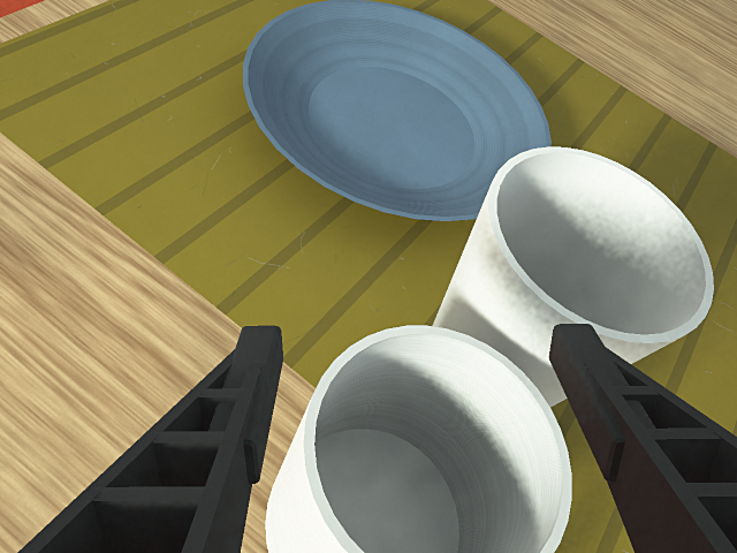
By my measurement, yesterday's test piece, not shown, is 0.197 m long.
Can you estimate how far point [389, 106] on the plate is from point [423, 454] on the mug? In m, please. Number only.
0.218

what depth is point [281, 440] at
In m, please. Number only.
0.254

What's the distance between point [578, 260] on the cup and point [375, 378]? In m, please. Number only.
0.107

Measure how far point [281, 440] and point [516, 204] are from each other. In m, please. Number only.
0.134

